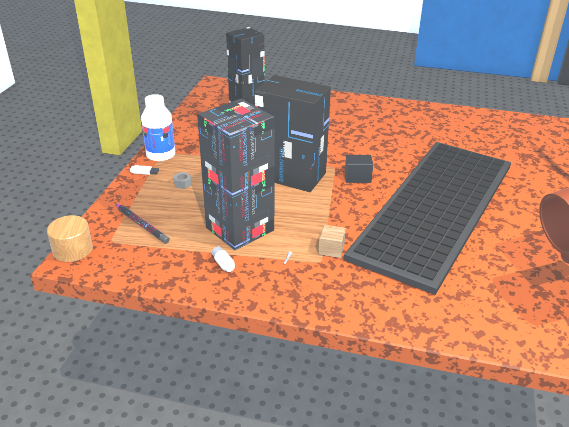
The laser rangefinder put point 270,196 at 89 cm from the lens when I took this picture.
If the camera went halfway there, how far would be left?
It works out to 44.5 cm.
